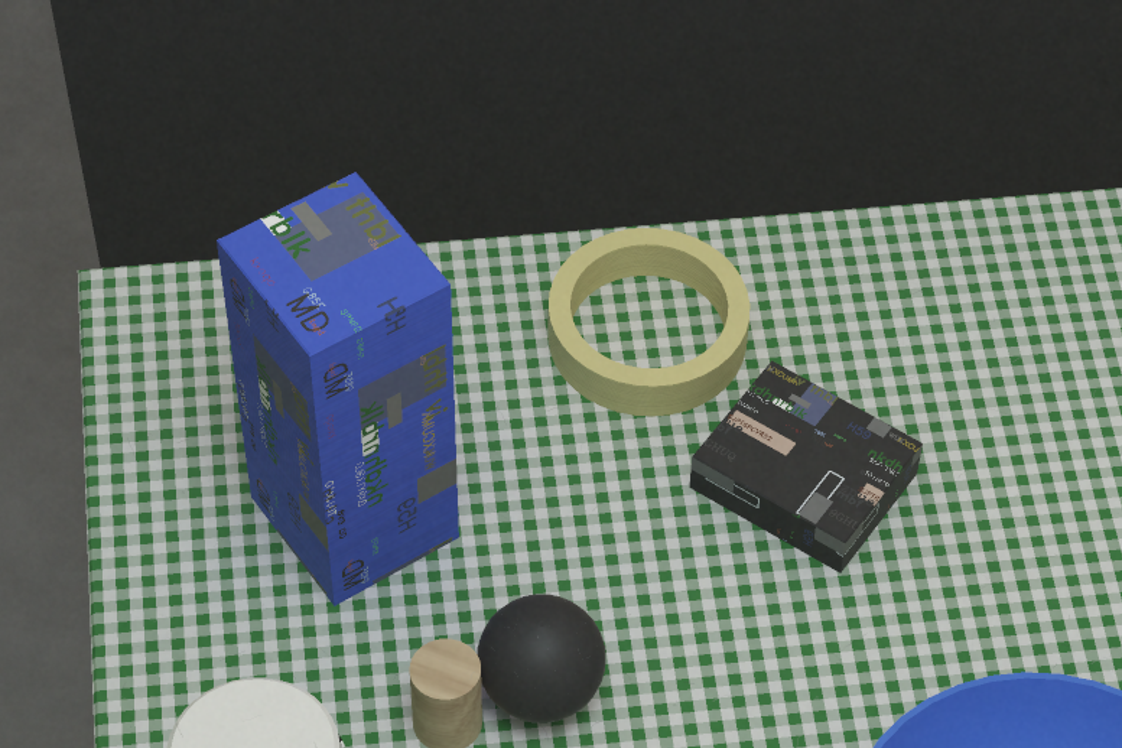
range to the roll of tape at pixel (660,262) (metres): 1.44
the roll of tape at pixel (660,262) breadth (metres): 0.1
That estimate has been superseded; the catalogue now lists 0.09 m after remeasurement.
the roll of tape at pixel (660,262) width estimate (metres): 0.09
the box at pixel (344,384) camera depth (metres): 1.14
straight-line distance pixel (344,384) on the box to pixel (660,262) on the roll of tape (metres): 0.26
